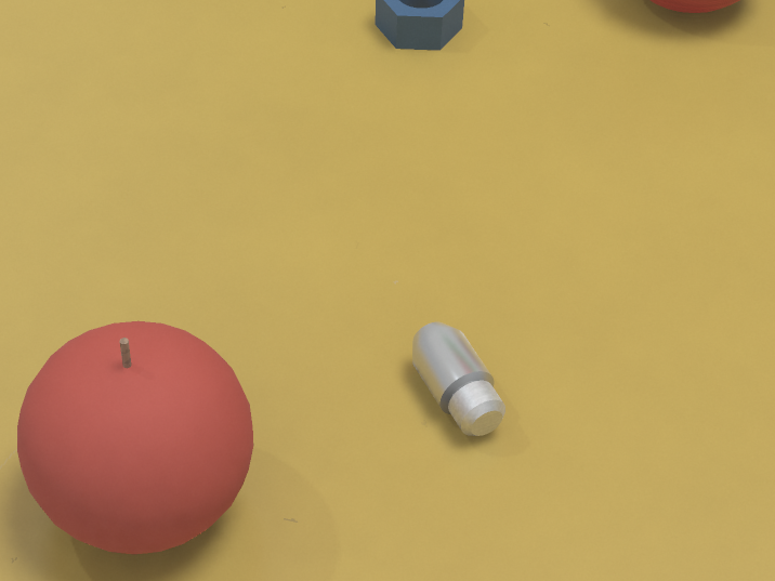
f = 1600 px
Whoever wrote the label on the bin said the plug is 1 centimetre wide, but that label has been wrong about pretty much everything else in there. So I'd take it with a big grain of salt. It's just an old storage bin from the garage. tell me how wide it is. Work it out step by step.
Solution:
Depth ≈ 52.3 cm
Edges: (433, 395), (482, 362)
Size in pixels = √((482 − 433)² + (395 − 362)²) = 59 px
Real size = depth × size in pixels / focal length = 52.3 × 59 / 1600 = 1.9 cm
